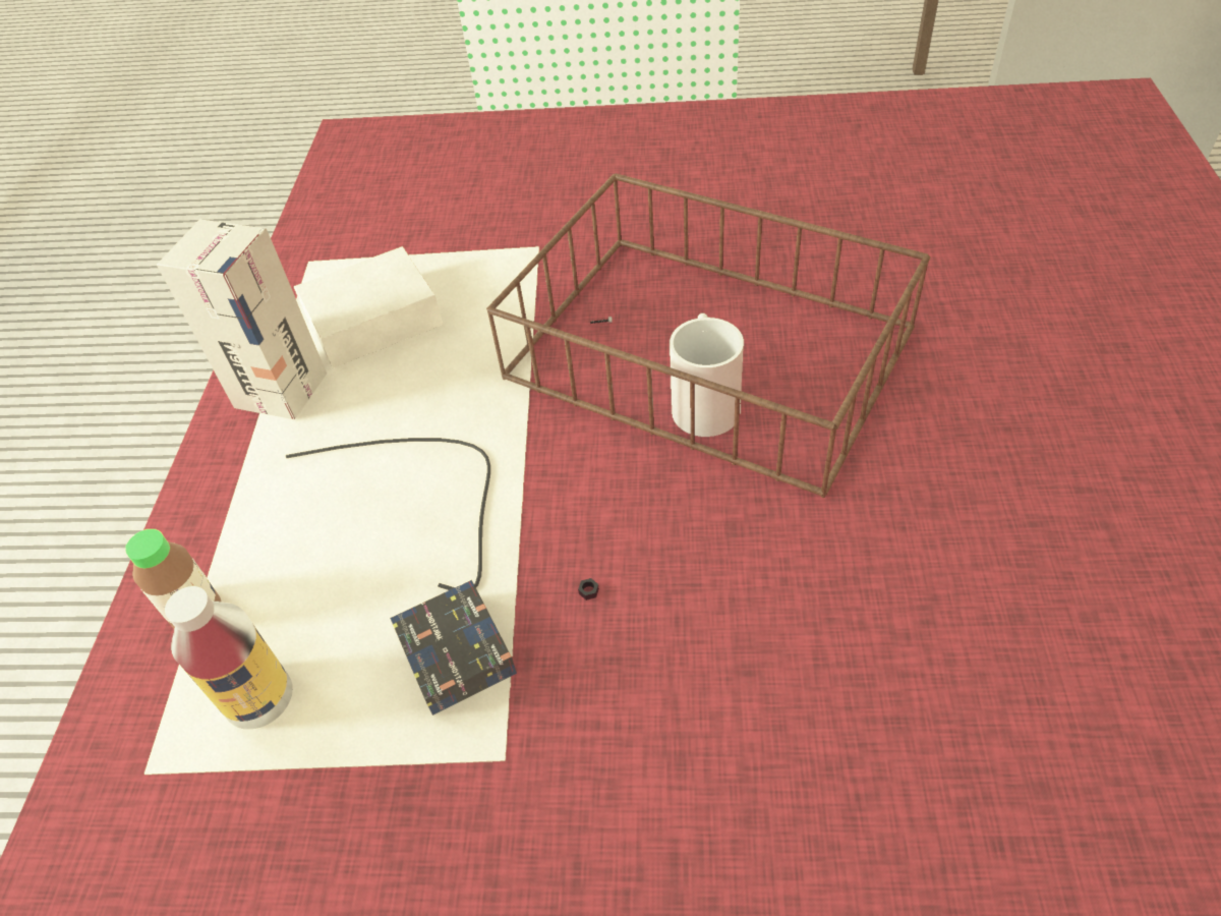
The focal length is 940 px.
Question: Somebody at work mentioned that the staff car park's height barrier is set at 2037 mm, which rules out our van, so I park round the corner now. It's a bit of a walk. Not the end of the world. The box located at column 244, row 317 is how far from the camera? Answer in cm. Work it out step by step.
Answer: Actual span ~ 10.3 cm
Opposite edges: (200, 344), (293, 294)
Span in pixels = sqrt((293 - 200)**2 + (344 - 294)**2) = 106 px
Depth = focal length * actual span / span in pixels = 940 * 10.3 / 106 = 91.3 cm
